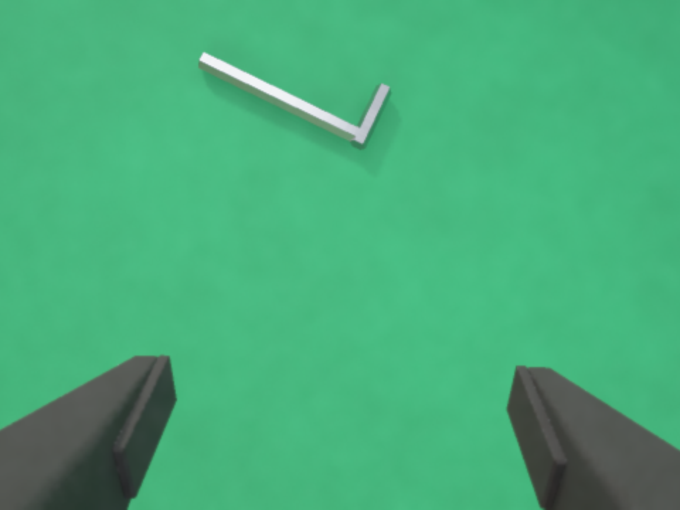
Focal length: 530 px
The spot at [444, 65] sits 226 millimeters from the camera.
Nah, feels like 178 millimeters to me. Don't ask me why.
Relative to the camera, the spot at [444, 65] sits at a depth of 226 millimeters.
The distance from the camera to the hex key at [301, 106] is 206 millimeters.
